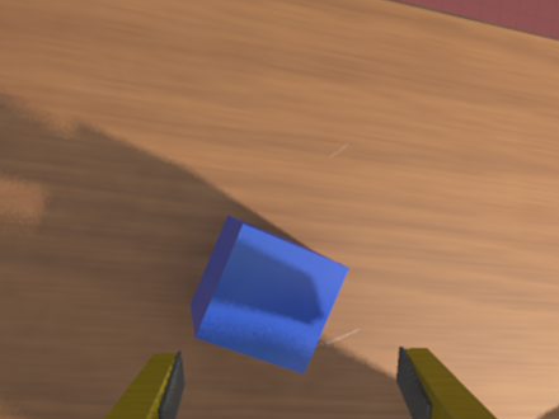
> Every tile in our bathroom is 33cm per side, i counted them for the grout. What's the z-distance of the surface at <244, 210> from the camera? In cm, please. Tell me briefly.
Looks like 17.4cm.
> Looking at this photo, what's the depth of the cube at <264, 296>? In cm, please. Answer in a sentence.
The camera is 13.8cm from the cube at <264, 296>.
